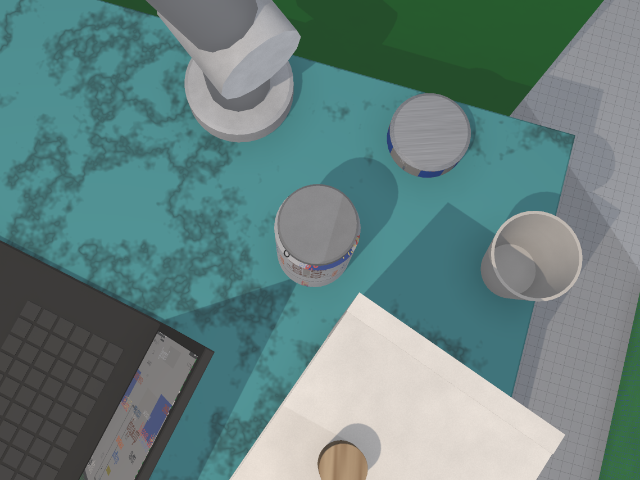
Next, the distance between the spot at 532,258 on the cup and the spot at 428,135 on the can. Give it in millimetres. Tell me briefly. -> It comes to 170 mm.
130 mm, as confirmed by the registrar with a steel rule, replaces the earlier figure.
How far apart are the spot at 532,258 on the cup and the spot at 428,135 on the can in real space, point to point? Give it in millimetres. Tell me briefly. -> Straight line: 130 mm.
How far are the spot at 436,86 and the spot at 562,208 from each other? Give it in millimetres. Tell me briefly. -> Straight line: 282 mm.
